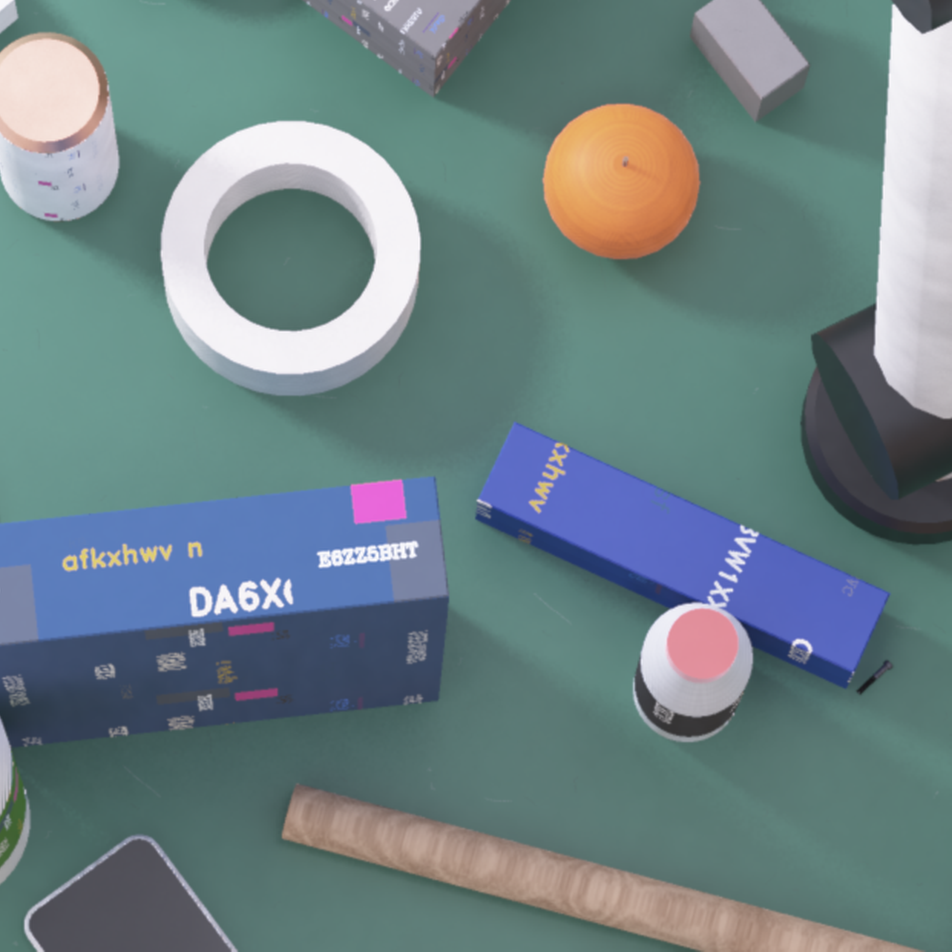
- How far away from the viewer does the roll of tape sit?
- approximately 2.75 m
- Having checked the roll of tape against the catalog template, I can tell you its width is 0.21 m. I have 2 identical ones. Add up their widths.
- 0.42 m
